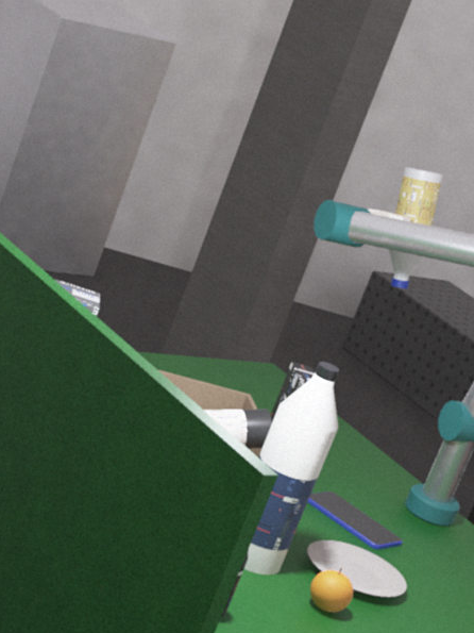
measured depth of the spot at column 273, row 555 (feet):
9
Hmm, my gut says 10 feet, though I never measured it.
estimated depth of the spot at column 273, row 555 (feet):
9
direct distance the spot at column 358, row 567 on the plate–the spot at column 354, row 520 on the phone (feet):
0.5
